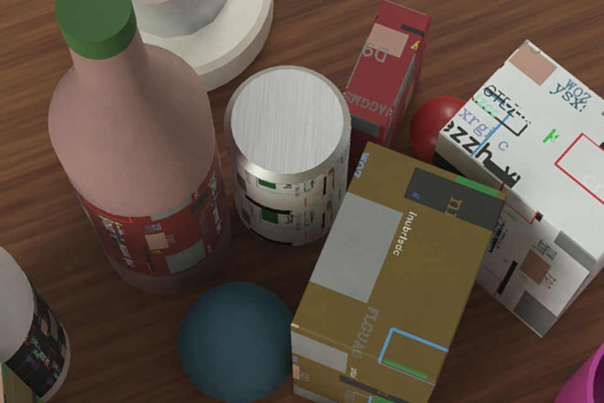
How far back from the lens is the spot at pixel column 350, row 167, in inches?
I'd estimate 32.9 inches.
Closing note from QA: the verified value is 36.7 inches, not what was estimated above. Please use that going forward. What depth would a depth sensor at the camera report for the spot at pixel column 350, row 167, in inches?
Based on your figure, 36.7 inches.
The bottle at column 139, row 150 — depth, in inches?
Depth: 27.1 inches.
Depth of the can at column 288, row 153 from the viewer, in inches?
It's 31.2 inches away.
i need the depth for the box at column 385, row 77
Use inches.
33.5 inches.
